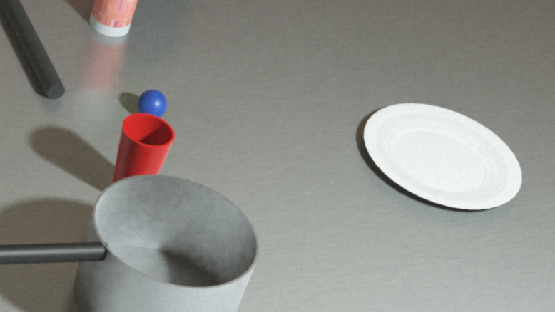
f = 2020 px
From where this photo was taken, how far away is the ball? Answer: about 8.8 feet
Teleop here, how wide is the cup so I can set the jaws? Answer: about 0.2 feet
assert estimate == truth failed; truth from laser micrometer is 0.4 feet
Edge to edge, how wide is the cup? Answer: 0.4 feet
